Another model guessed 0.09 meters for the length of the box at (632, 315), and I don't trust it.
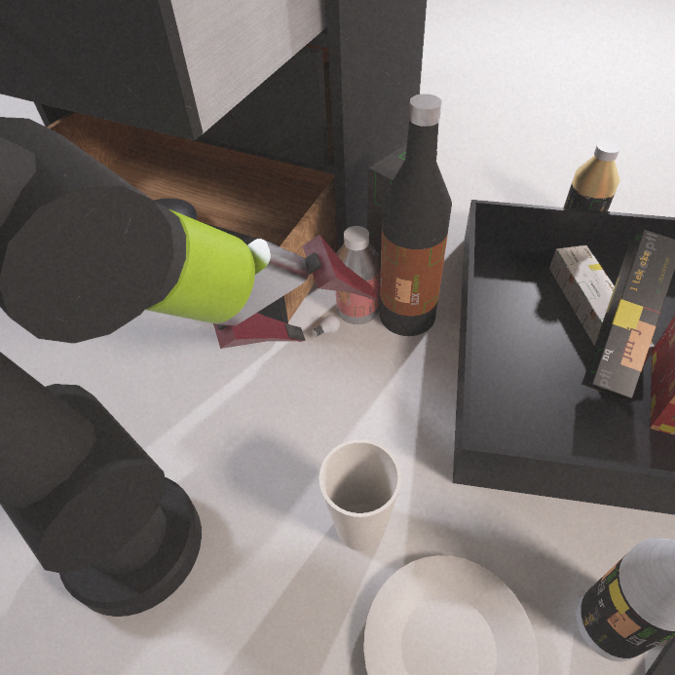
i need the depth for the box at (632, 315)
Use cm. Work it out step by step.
Physical size ~ 18.8 cm
Edge pixels: (606, 392), (658, 235)
Size in pixels = sqrt((658 - 606)**2 + (392 - 235)**2) = 165 px
Focal length ~ 550 px
Distance from the camera = focal length * physical size / size in pixels = 550 * 18.8 / 165 = 62.7 cm
